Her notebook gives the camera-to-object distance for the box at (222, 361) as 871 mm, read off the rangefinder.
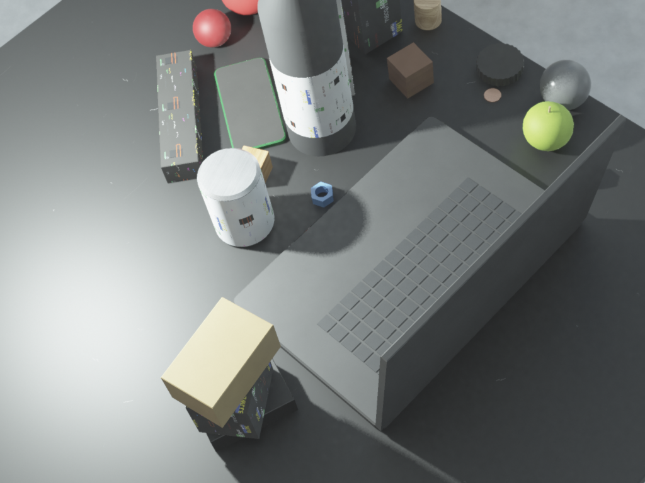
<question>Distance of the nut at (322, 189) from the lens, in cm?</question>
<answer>107.9cm</answer>
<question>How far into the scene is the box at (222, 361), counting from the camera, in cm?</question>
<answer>87.1cm</answer>
